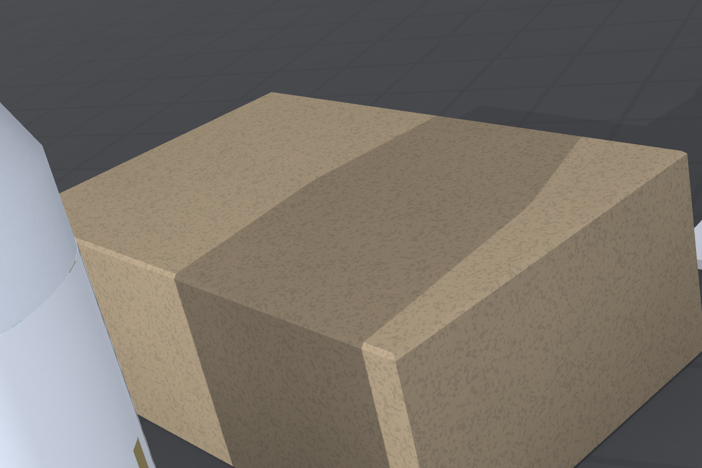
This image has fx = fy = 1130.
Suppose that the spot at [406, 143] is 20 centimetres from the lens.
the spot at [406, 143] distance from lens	20 centimetres
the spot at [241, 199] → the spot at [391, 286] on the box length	4.8 centimetres
